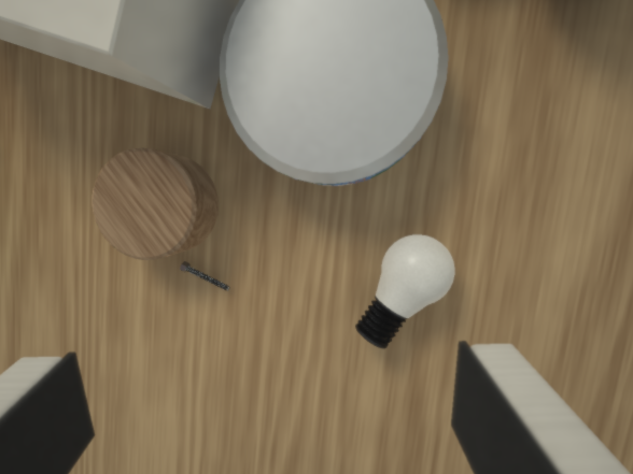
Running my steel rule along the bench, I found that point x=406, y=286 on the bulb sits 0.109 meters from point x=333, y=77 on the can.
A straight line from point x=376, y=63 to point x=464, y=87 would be 0.068 meters long.
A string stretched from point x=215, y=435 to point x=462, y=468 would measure 0.163 meters.
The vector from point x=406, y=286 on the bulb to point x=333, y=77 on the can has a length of 0.109 meters.
